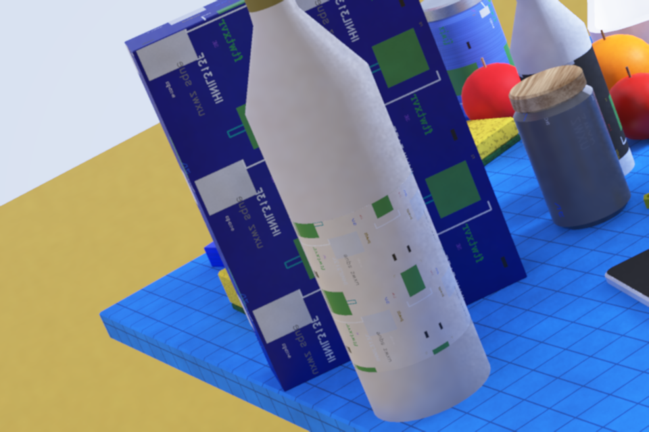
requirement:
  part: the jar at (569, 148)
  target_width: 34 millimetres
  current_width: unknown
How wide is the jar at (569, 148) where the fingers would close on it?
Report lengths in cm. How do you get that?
Distance from the camera: about 136.4 cm
Edge pixels: (530, 162), (608, 133)
Size in pixels = sqrt((608 - 530)^2 + (162 - 133)^2) = 83 px
Focal length: about 1730 px
Physical size = distance from the camera * size in pixels / focal length = 136.4 * 83 / 1730 = 6.5 cm
